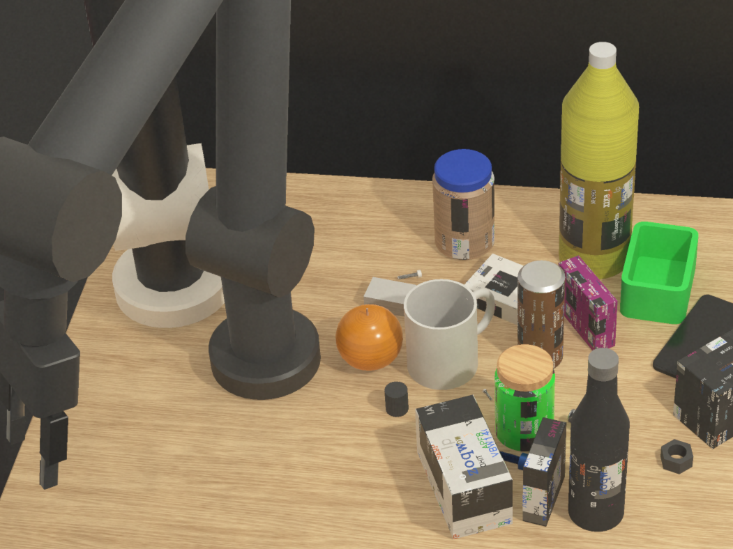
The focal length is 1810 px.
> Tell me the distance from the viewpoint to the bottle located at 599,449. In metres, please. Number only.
1.83
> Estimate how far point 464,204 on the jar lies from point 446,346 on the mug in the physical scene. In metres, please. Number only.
0.22
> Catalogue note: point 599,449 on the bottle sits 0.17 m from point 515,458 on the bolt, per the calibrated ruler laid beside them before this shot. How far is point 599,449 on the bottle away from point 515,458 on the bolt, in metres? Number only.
0.17
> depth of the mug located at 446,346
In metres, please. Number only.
2.02
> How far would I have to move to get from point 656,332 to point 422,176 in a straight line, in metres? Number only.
0.58
